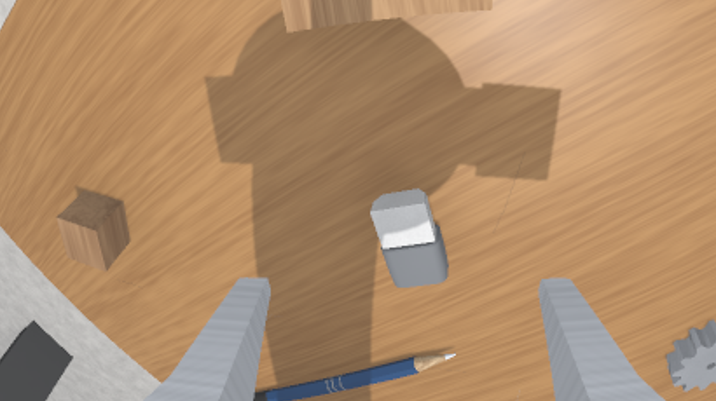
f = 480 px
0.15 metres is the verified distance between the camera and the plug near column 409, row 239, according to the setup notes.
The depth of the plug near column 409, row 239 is 0.15 metres.
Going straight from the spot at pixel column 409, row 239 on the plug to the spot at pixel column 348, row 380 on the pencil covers 0.092 metres.
